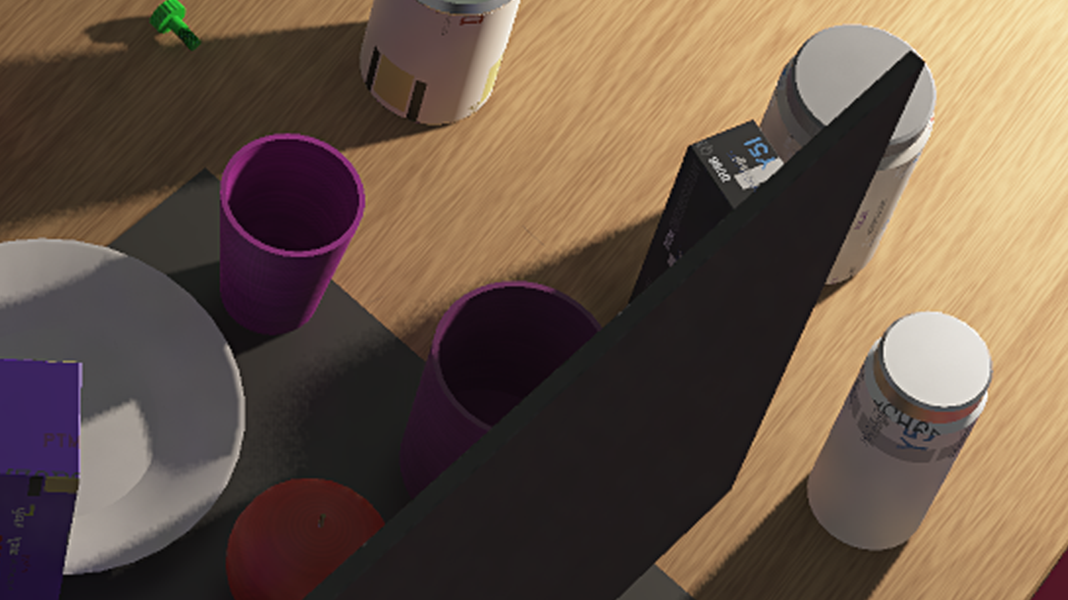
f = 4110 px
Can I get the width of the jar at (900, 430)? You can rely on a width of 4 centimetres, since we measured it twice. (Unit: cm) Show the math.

Real span = 4.0 cm (given)
There's nothing to calculate: the width is 4.0 cm.
